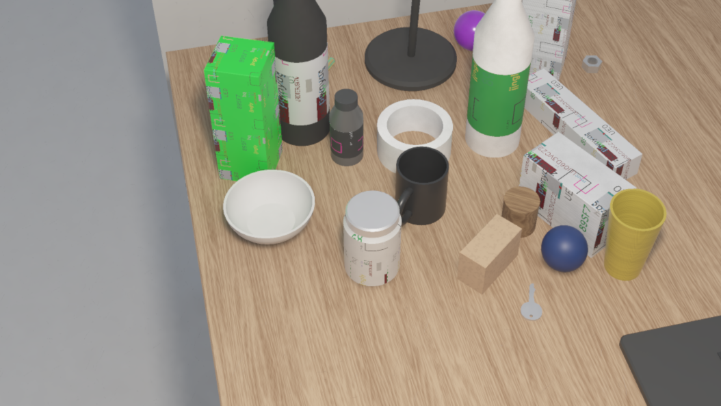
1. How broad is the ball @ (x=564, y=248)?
Width-wise, the ball @ (x=564, y=248) comes in at 0.055 m.
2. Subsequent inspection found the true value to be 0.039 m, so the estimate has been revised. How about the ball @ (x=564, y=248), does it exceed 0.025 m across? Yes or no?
Yes.
